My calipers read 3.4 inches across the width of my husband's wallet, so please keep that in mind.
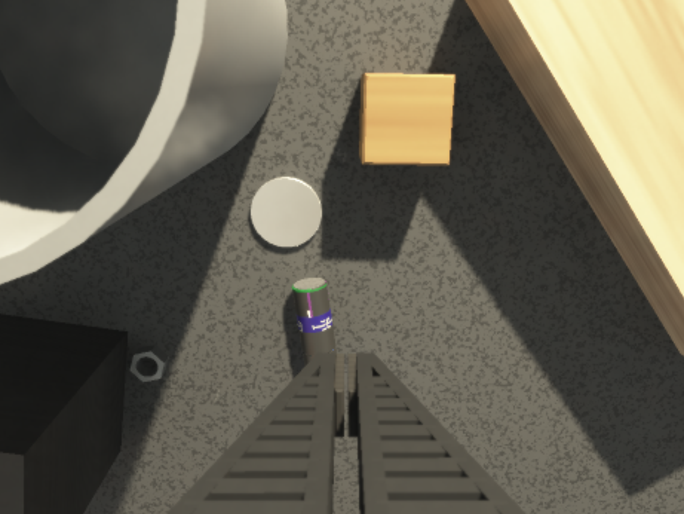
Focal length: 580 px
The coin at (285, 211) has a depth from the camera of 6.7 inches.
